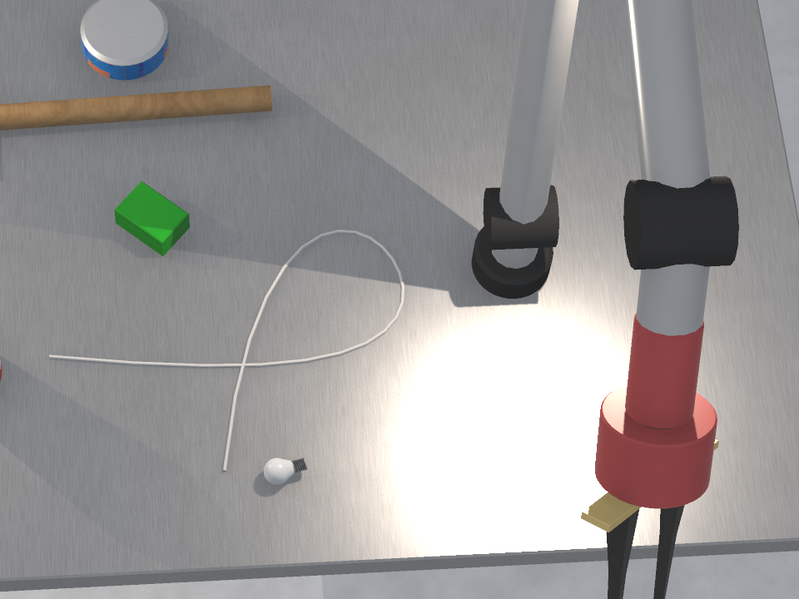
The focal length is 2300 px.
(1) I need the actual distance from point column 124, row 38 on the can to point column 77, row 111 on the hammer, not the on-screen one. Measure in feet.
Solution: 0.3 ft
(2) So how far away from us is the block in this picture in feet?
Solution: 7 ft
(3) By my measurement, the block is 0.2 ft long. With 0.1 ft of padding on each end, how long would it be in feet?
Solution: 0.4 ft
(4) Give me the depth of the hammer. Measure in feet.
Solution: 6.9 ft
